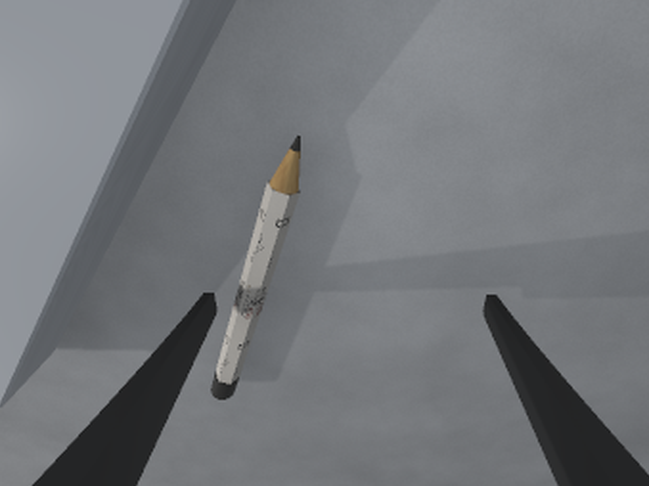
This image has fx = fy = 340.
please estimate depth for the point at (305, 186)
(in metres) 0.108 metres.
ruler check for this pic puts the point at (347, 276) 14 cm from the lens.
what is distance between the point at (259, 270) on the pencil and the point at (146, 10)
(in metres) 0.084 metres.
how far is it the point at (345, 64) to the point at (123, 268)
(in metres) 0.119 metres.
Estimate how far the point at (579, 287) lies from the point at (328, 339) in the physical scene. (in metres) 0.109 metres.
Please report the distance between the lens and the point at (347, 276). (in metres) 0.14 metres.
